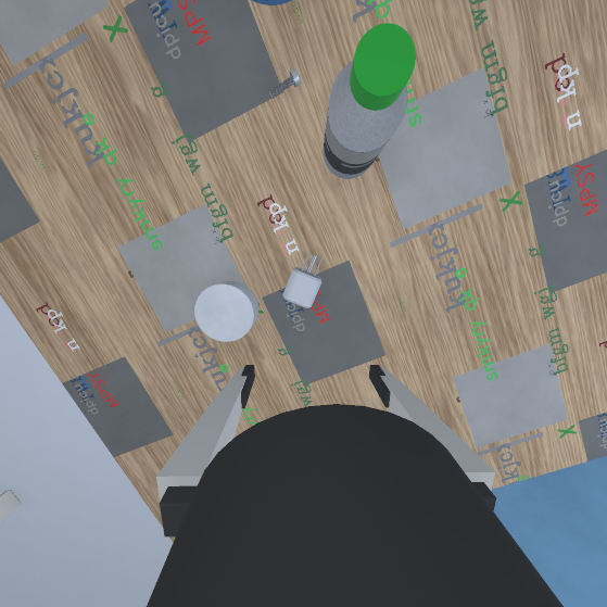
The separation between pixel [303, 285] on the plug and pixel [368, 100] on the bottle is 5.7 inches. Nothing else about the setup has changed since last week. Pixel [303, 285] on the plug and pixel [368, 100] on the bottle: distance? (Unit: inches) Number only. 5.7
